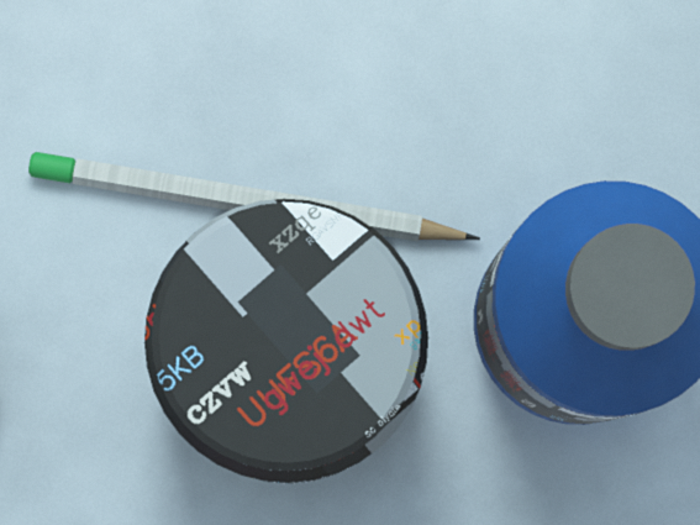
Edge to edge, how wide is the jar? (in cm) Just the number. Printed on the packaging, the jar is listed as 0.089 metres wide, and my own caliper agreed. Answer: 8.9
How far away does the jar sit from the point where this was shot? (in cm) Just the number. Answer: 81.3
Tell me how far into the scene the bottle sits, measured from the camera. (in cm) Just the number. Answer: 77.4
